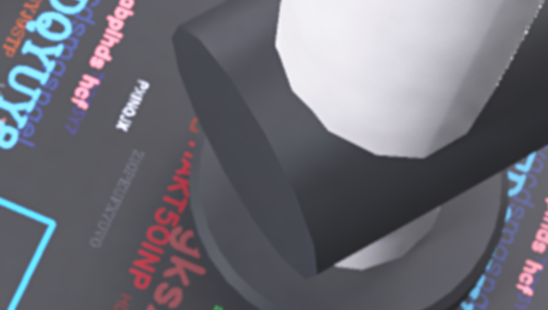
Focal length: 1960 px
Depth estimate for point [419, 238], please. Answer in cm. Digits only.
77.7

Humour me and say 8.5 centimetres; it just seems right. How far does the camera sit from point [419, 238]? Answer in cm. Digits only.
77.7

